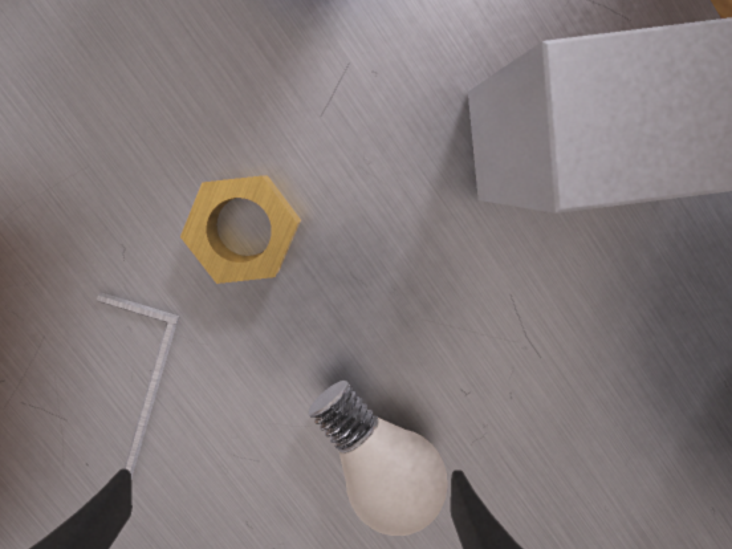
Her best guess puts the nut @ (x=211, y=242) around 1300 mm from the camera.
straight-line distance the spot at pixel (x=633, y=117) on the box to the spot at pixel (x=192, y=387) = 163 mm
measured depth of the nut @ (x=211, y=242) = 195 mm
